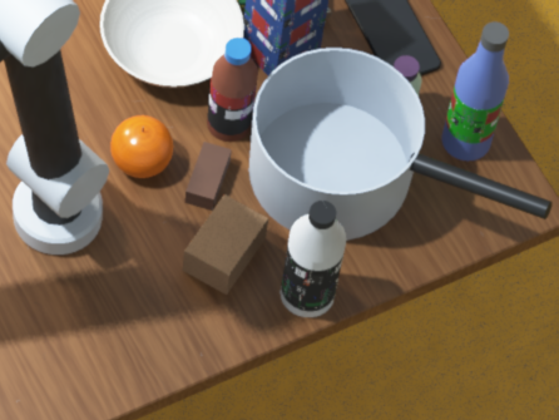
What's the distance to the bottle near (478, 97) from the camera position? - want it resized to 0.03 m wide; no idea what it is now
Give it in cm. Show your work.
Real span ≈ 5.8 cm
Edges: (455, 84), (503, 97)
Span in the image = √((503 − 455)² + (97 − 84)²) = 50 px
Focal length ≈ 2560 px
Distance = focal length × real span / span in the image = 2560 × 5.8 / 50 = 297.0 cm
